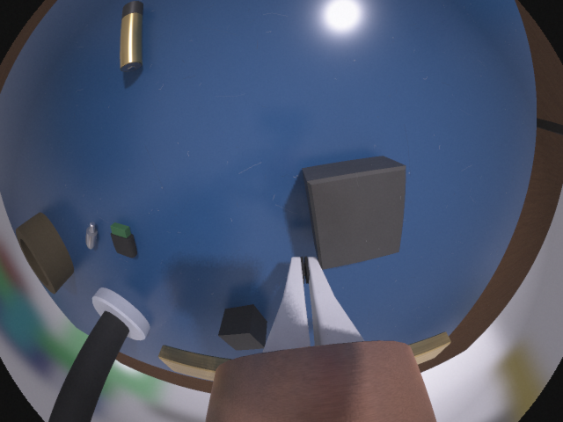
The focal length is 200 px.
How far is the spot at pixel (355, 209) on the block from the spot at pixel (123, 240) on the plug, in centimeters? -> That's roughly 16.1 centimetres.
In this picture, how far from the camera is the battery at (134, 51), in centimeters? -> I'd estimate 6.2 centimetres.
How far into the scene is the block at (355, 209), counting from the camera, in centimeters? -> 8.4 centimetres, roughly.
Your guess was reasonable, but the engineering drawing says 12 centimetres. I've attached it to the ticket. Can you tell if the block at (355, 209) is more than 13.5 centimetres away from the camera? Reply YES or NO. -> NO
